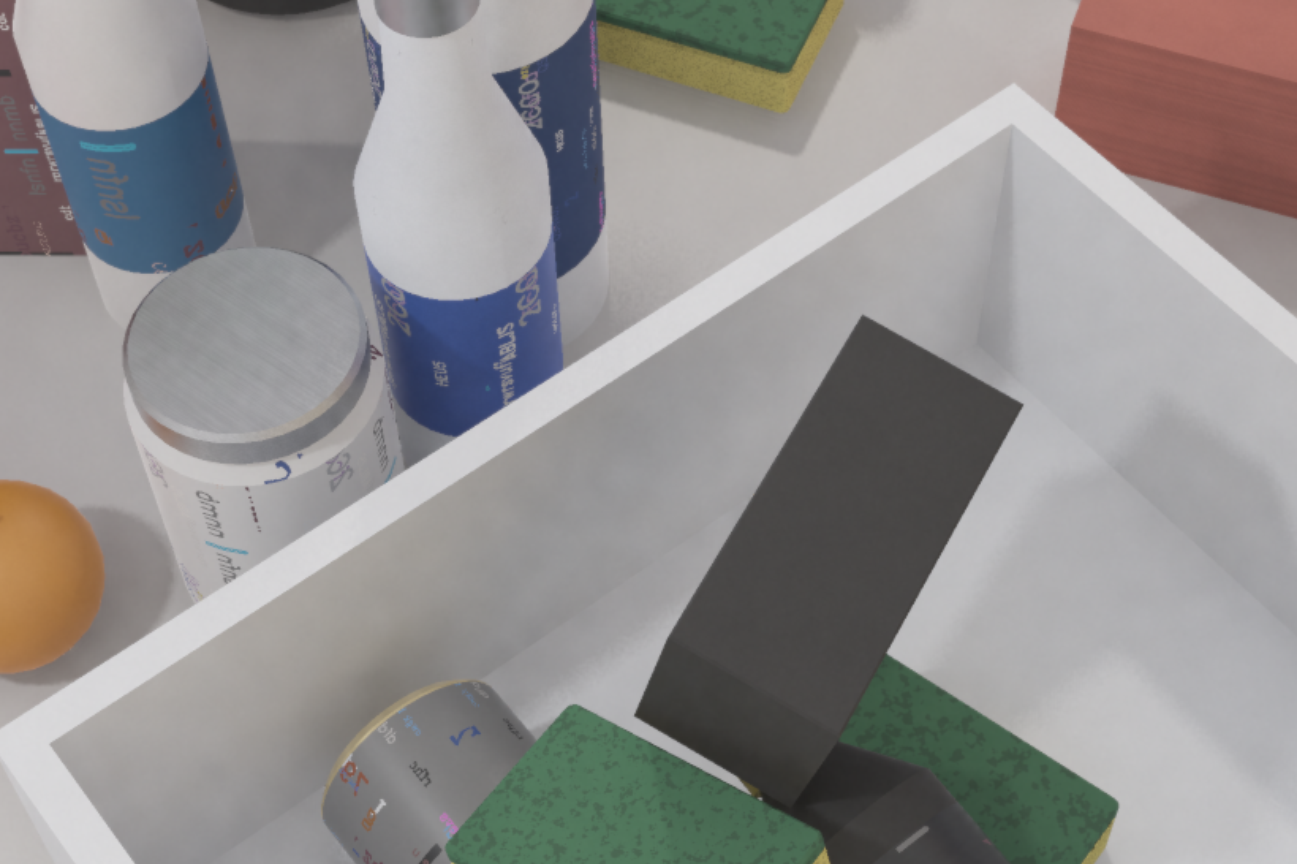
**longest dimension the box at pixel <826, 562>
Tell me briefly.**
Maybe 12.9cm.

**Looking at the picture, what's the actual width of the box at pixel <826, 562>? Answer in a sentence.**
My estimate is 5.1cm.

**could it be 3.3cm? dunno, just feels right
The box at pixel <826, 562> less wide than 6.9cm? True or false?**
True

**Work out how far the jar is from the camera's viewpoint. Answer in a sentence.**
It's roughly 70.1cm from the lens.

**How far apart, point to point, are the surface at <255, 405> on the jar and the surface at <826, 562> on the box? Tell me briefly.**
Around 18.2cm.

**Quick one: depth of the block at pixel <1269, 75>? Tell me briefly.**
Estimated at 83.4cm.

